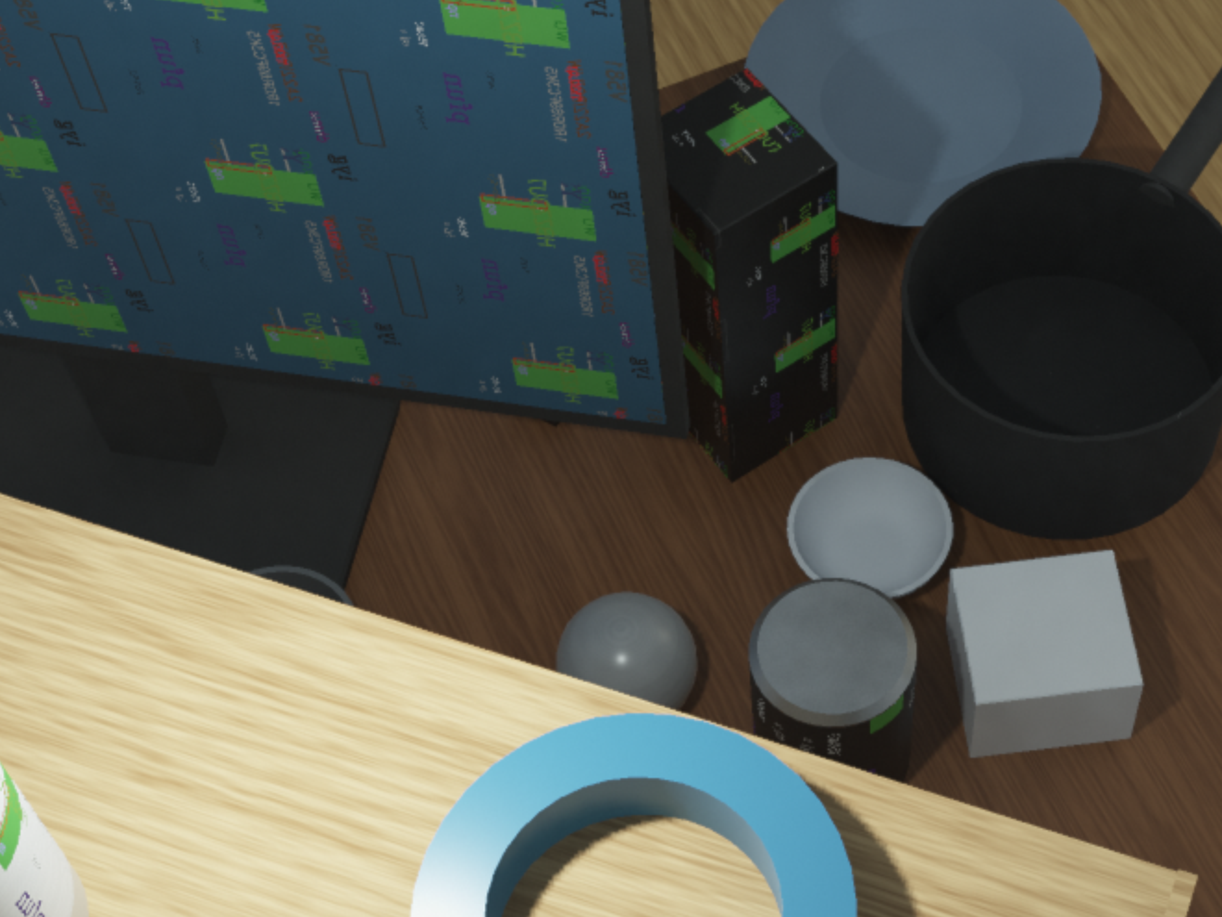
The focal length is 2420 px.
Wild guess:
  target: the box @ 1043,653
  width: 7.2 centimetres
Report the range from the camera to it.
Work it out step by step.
True size: about 8.3 cm
Edge pixels: (954, 664), (1132, 642)
Apparent size = sqrt((1132 - 954)^2 + (664 - 642)^2) = 179 px
Distance = focal length * true size / apparent size = 2420 * 8.3 / 179 = 112.2 cm
